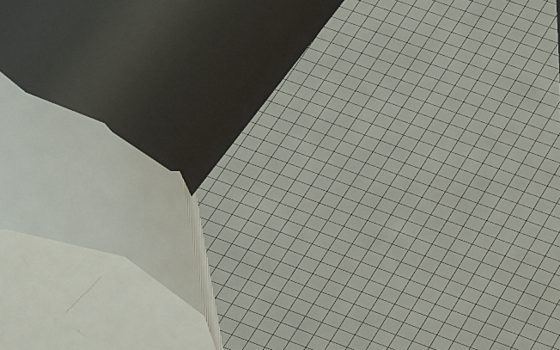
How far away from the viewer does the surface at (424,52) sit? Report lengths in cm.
It's roughly 213.1 centimetres from the lens.

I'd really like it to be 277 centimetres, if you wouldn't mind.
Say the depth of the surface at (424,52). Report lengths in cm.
Depth: 213.1 centimetres.

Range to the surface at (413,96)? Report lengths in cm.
Its depth is about 210.5 centimetres.

